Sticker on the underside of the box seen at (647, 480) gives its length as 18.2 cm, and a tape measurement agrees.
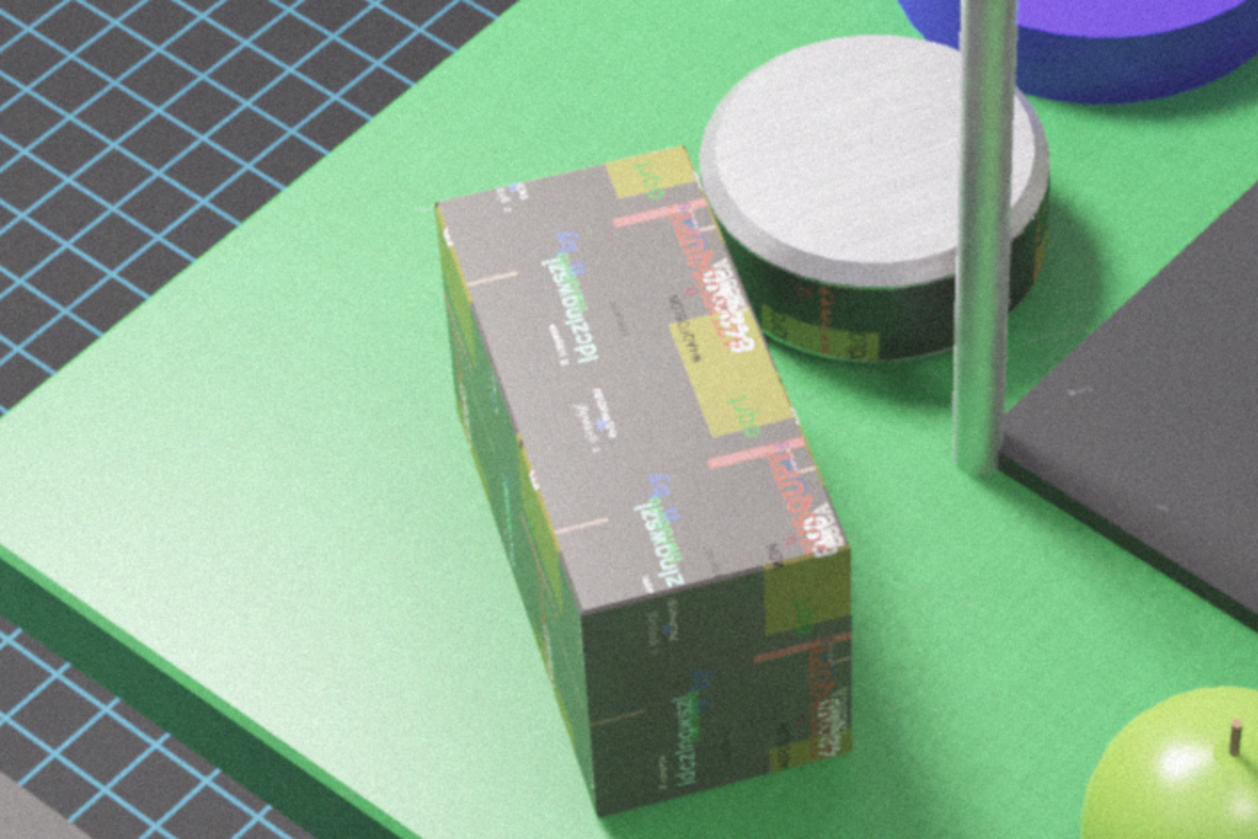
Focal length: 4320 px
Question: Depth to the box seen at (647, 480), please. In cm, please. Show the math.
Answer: Physical span ~ 18.2 cm (from the question)
Endpoints: (549, 176), (755, 776)
Apparent span = sqrt((755 - 549)**2 + (776 - 176)**2) = 634 px
Distance from the camera = focal length * physical span / apparent span = 4320 * 18.2 / 634 = 124.0 cm
